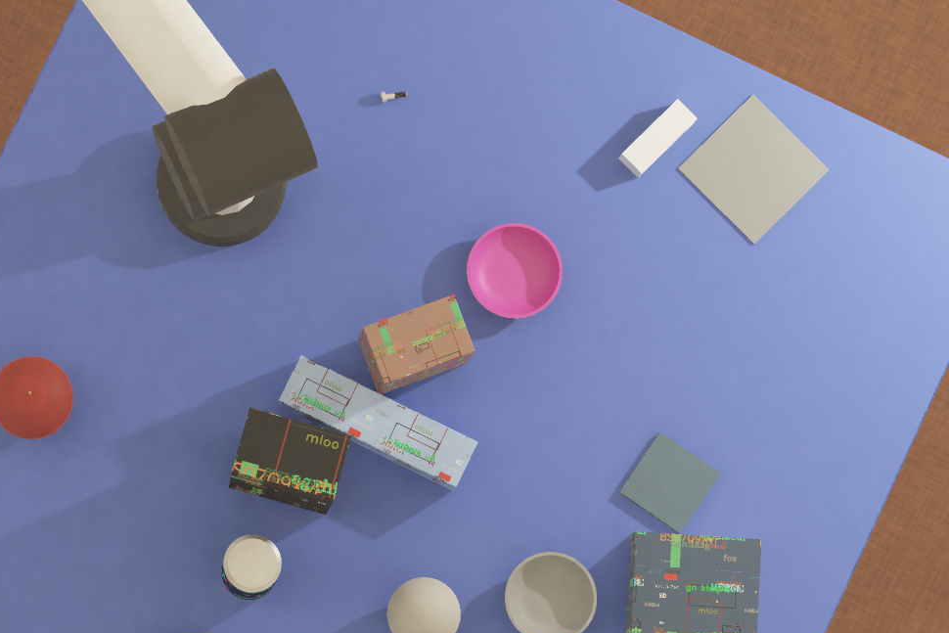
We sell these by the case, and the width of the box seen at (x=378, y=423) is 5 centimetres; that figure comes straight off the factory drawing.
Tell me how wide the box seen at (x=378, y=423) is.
5 centimetres

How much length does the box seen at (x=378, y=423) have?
It's 18 centimetres long.

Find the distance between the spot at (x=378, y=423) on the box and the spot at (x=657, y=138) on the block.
37 centimetres

